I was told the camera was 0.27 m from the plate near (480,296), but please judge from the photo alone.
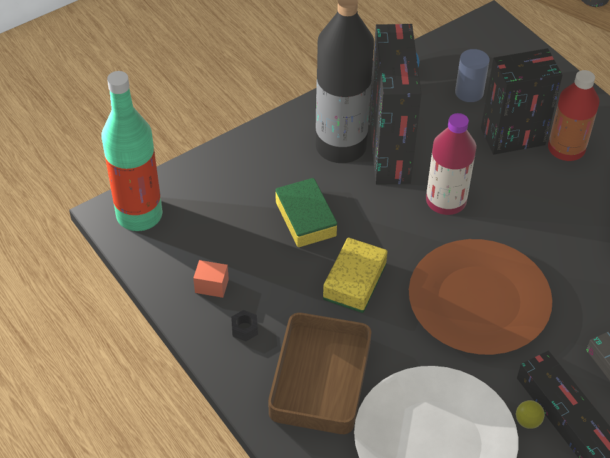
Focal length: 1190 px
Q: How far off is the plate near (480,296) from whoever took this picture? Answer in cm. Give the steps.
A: Real size ≈ 21.7 cm
Endpoints: (409, 296), (551, 296)
Size in the image = 551 - 409 = 142 px
Depth = focal length × real size / size in the image = 1190 × 21.7 / 142 = 181.9 cm
